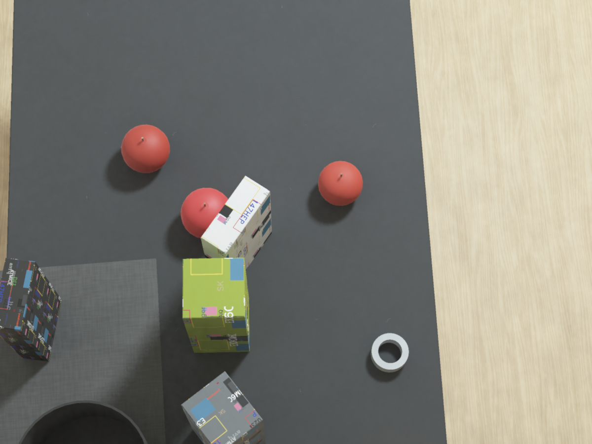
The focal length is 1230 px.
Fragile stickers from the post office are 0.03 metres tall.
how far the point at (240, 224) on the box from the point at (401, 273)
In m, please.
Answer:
0.28 metres
